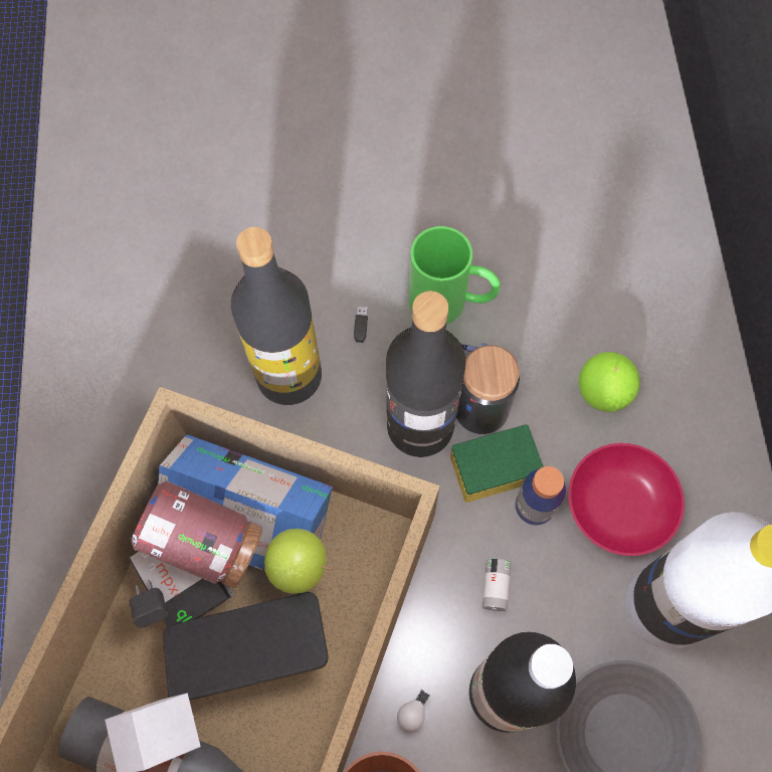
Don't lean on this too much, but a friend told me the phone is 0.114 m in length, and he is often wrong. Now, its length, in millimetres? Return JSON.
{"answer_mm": 154}
